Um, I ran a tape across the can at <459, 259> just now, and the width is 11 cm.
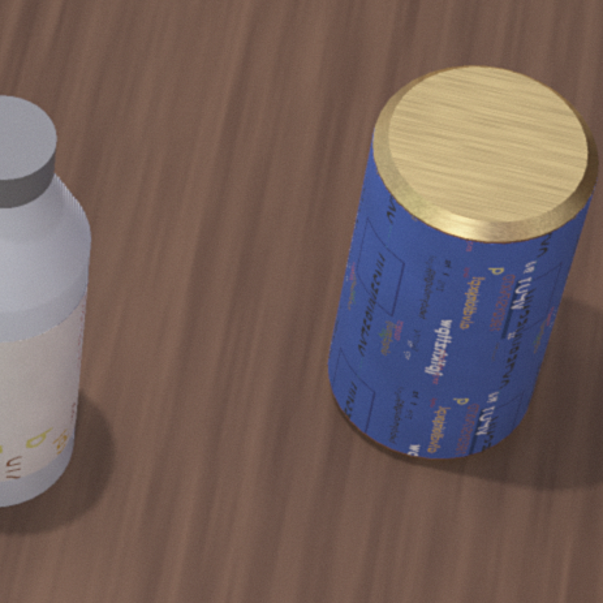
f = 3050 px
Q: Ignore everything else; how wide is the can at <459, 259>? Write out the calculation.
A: Real span: about 11.0 cm (as stated)
So the width is 11.0 cm.
